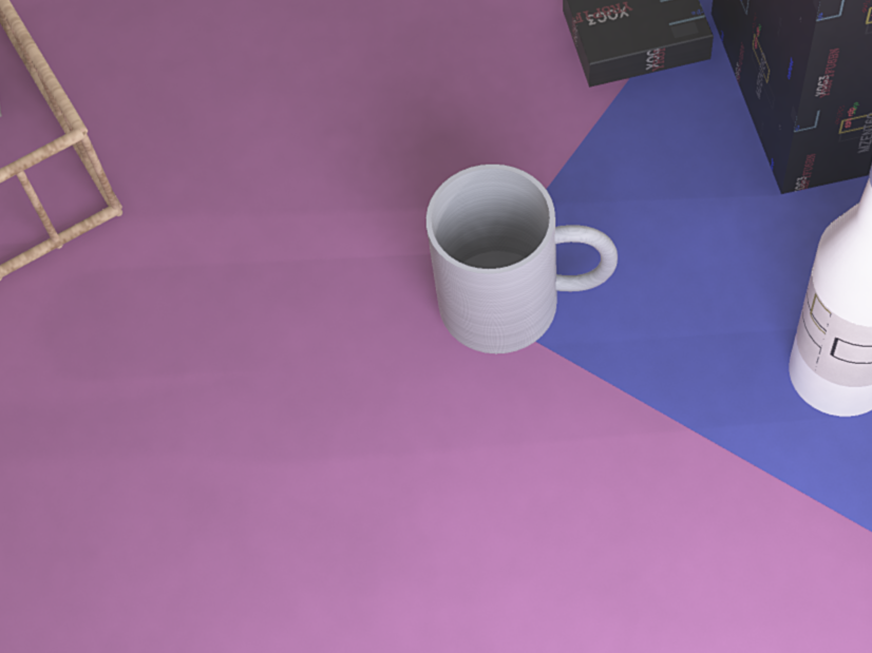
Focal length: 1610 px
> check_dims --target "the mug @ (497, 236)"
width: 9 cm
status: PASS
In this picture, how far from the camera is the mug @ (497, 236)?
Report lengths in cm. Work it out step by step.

Actual span: about 9.0 cm, as given
Edges: (439, 305), (553, 206)
Apparent span = sqrt((553 - 439)^2 + (305 - 206)^2) = 151 px
Distance = focal length * actual span / apparent span = 1610 * 9.0 / 151 = 96.0 cm
